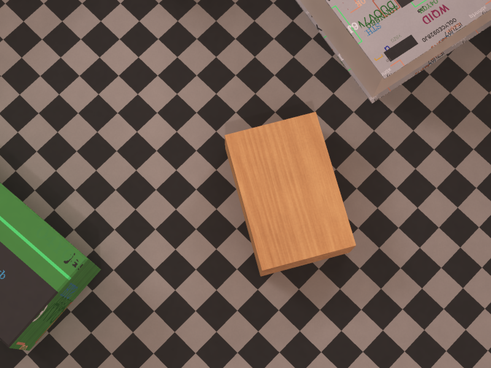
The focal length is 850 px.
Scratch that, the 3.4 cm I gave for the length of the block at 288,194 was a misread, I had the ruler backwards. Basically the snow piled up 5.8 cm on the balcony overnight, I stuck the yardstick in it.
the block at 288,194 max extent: 6.3 cm
